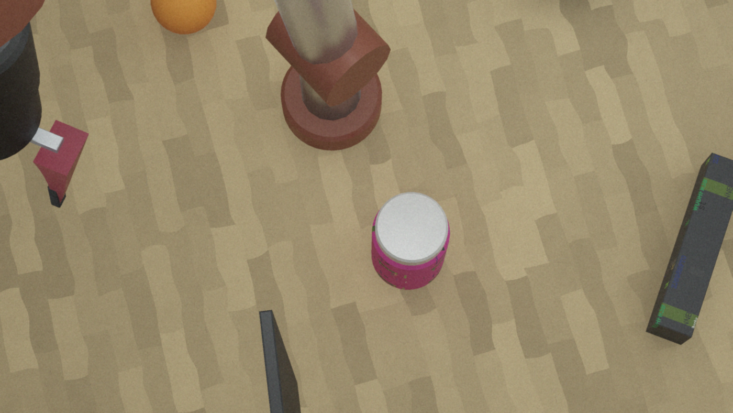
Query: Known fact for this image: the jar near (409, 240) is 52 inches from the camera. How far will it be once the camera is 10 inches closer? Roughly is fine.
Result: 42 inches
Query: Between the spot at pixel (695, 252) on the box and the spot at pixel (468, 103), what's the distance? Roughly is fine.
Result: 12 inches
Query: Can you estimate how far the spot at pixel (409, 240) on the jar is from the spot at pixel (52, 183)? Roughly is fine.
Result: 18 inches
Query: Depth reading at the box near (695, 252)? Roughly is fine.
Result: 55 inches
